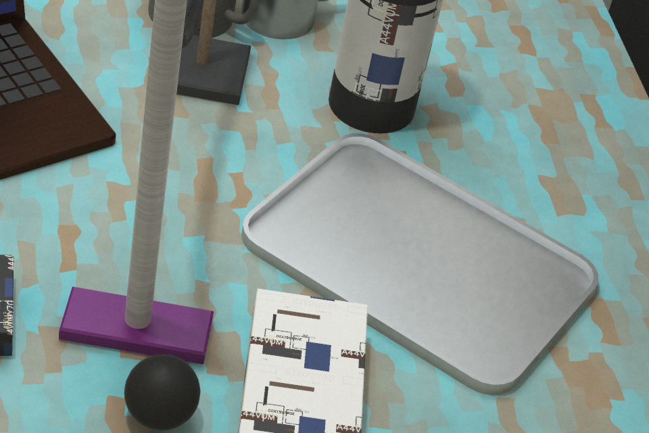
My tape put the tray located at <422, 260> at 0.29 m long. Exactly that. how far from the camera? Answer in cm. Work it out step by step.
Physical span = 29.0 cm, as given
Endpoints: (291, 176), (554, 339)
Span in the image = sqrt((554 - 291)^2 + (339 - 176)^2) = 309 px
Focal length ≈ 1580 px
Depth = focal length * physical span / span in the image = 1580 * 29.0 / 309 = 148.3 cm
